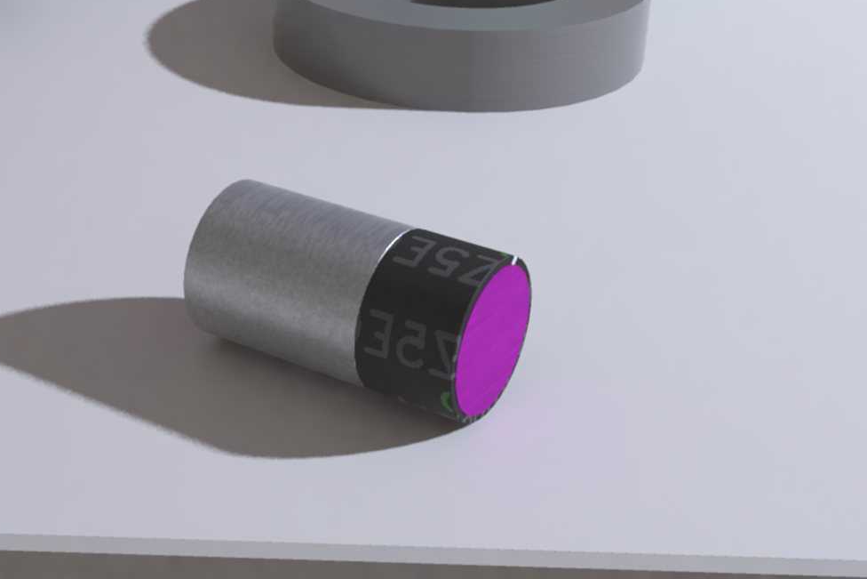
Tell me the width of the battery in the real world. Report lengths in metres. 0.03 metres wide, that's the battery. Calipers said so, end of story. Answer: 0.03
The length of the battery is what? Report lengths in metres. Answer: 0.06
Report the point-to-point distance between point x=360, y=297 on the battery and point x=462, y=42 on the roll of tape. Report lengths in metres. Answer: 0.15
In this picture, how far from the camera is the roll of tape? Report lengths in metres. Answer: 0.41
